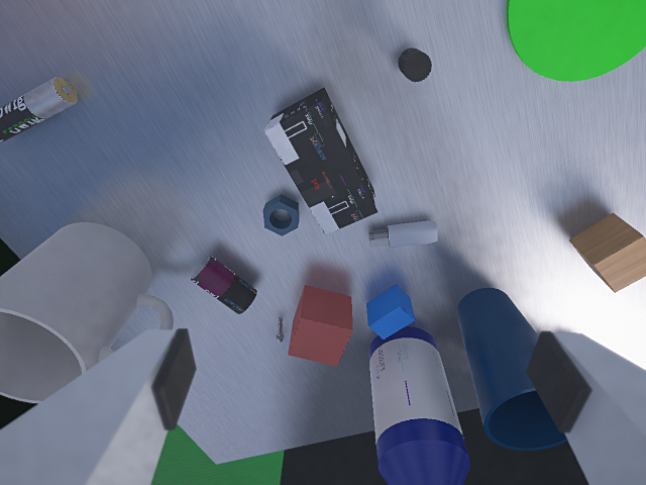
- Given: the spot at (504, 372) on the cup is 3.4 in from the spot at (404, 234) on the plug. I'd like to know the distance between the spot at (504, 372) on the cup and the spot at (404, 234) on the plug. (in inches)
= 3.4
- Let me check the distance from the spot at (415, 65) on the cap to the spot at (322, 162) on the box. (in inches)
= 2.3
